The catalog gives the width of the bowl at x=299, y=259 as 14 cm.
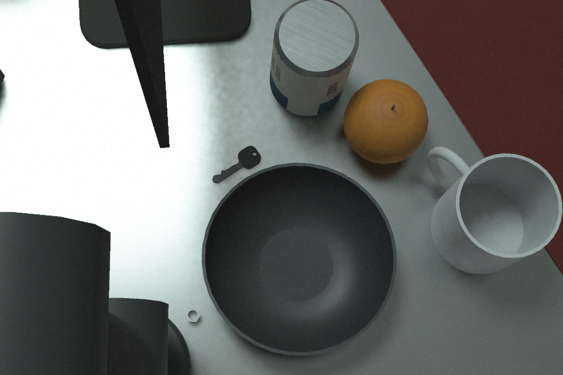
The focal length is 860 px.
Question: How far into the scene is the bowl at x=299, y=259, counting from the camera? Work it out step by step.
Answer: True span: about 14.0 cm (your figure)
Endpoints: (202, 259), (396, 259)
Span in pixels = 396 - 202 = 194 px
Depth = focal length * true span / span in pixels = 860 * 14.0 / 194 = 62.1 cm
